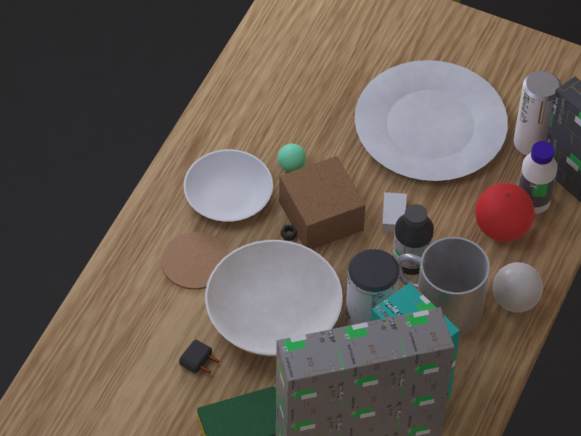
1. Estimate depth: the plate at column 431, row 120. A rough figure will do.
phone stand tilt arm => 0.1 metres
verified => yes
about 2.8 metres
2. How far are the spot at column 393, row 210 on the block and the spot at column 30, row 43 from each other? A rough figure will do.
about 1.6 metres
